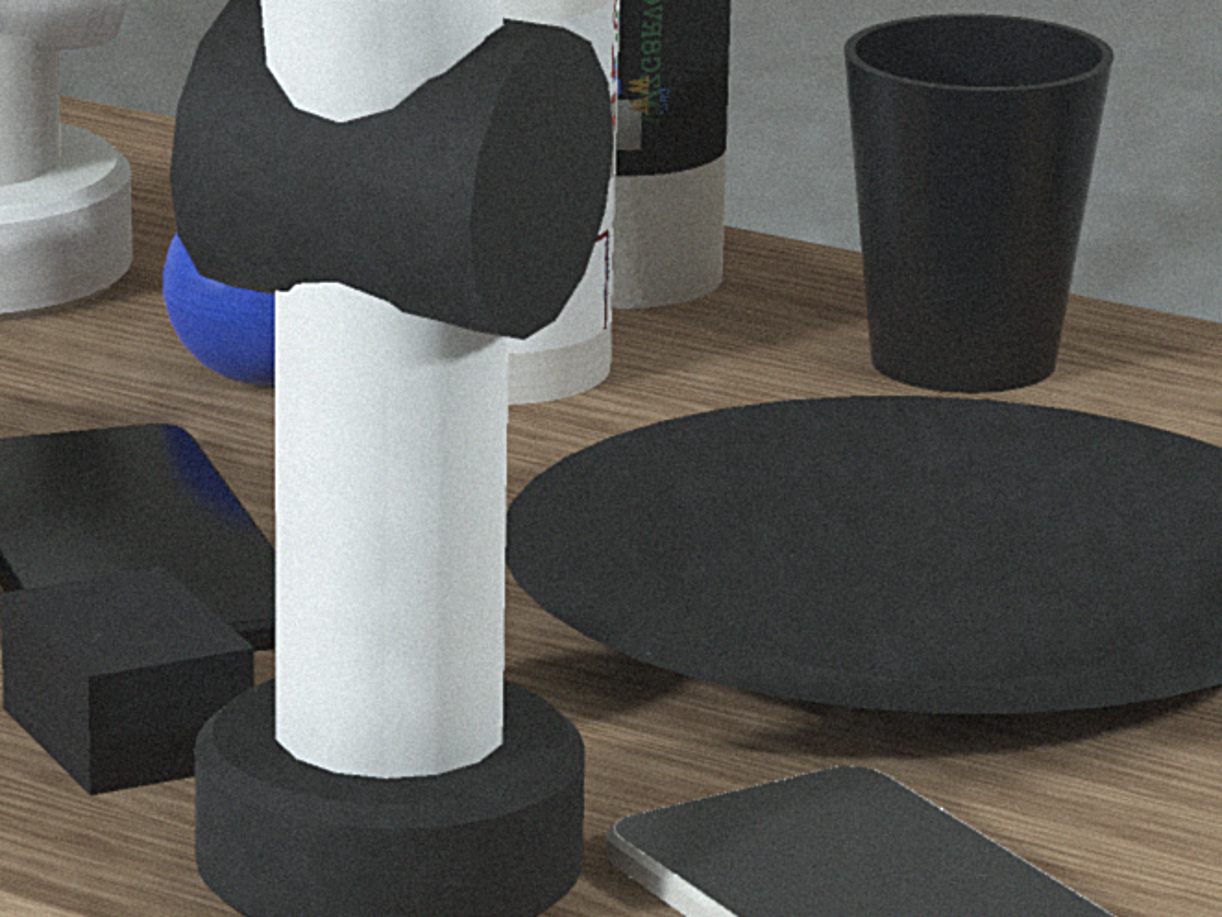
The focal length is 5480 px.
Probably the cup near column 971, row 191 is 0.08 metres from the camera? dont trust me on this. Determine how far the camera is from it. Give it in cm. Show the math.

True size ~ 6.1 cm
Edges: (858, 203), (1086, 203)
Size in the image = 1086 - 858 = 228 px
Distance = focal length * true size / size in the image = 5480 * 6.1 / 228 = 146.6 cm
